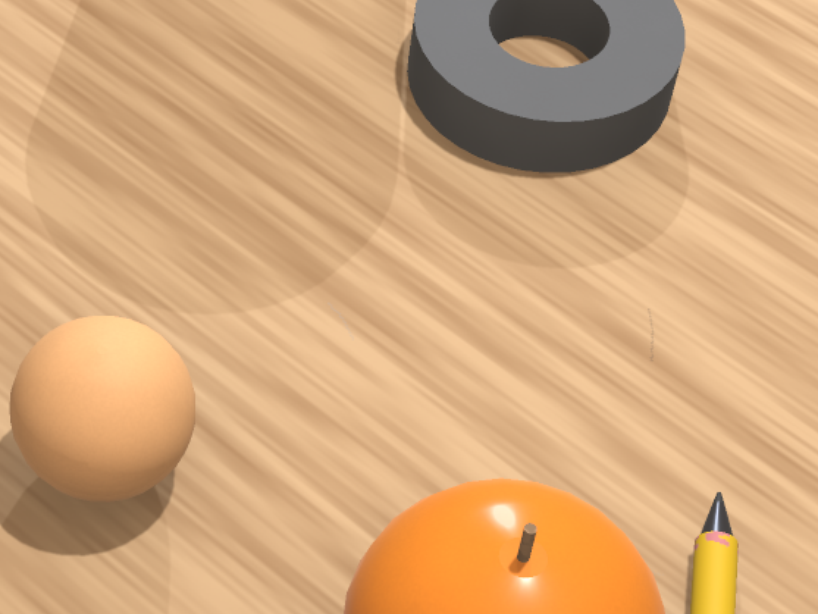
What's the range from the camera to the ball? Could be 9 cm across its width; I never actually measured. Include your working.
True size ≈ 4.2 cm
Edges: (9, 409), (194, 409)
Size in pixels = 194 − 9 = 185 px
Focal length ≈ 2250 px
Distance from the camera = focal length × true size ÷ size in pixels = 2250 × 4.2 ÷ 185 = 51.1 cm
